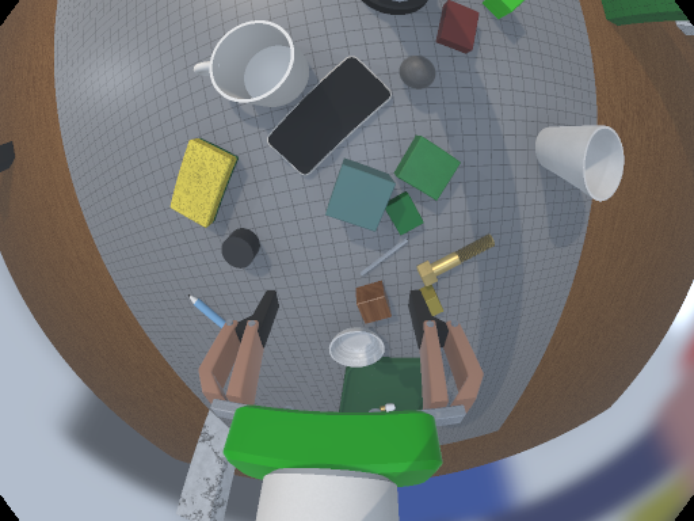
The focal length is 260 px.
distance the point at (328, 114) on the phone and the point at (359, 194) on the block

about 0.102 m

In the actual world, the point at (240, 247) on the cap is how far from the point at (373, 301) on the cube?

about 0.19 m

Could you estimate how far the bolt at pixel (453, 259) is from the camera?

about 0.33 m

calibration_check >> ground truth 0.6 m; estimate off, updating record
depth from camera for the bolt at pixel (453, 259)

0.6 m

